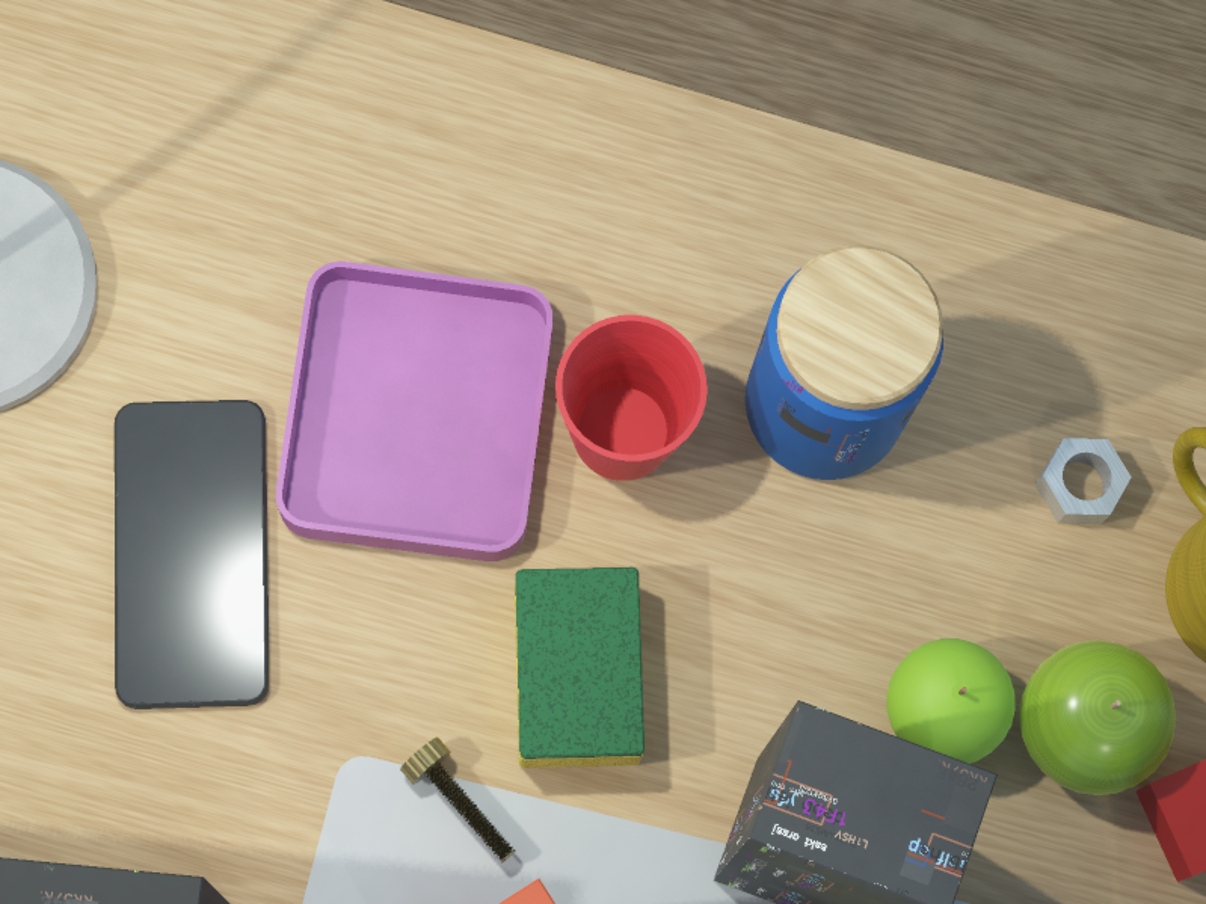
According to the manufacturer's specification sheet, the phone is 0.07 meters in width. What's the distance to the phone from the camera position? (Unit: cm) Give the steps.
Actual size ≈ 7.0 cm (from the question)
Edge pixels: (115, 555), (266, 553)
Size in pixels = √((266 - 115)² + (555 - 553)²) = 151 px
Focal length ≈ 2780 px
Distance from the camera = focal length · actual size / size in pixels = 2780 · 7.0 / 151 = 128.9 cm
